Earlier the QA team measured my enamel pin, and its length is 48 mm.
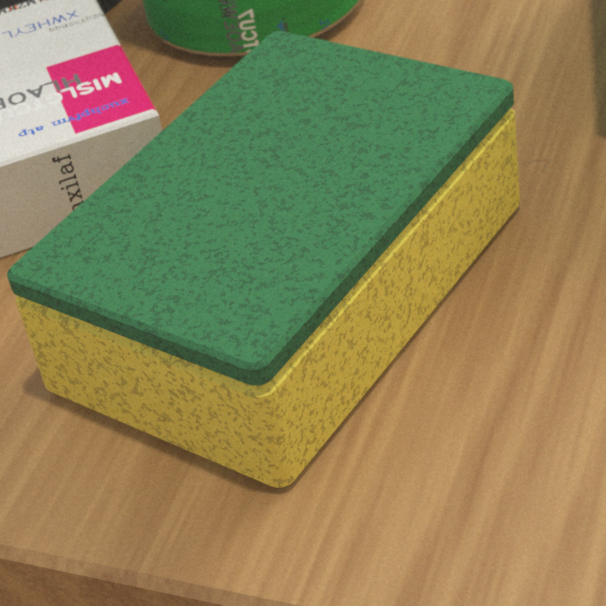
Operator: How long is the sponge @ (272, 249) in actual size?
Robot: about 106 mm
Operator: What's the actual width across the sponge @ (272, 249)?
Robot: about 73 mm
